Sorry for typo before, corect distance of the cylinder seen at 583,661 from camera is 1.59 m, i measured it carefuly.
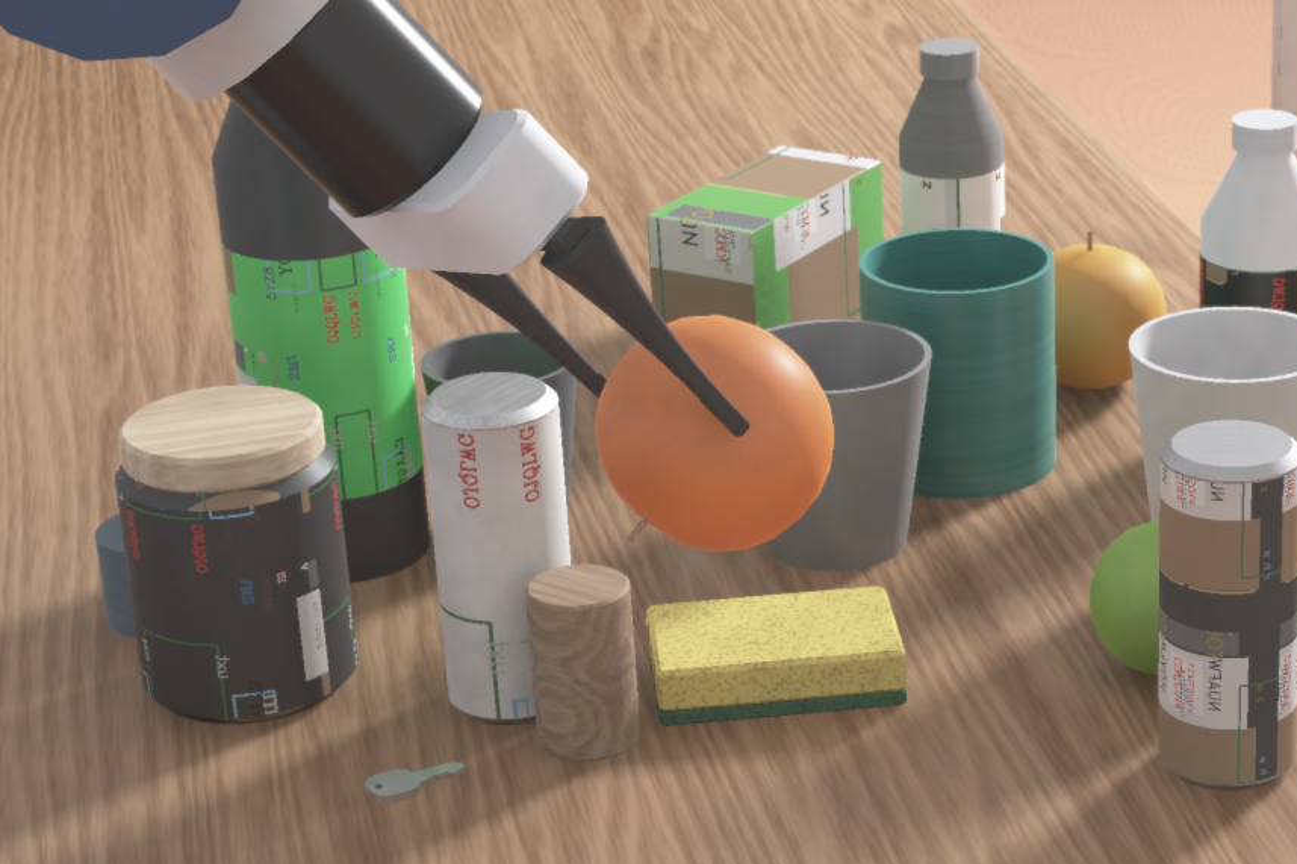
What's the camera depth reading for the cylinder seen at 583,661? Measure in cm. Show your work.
Depth = 159.0 cm (given)
Answer: 159.0 cm
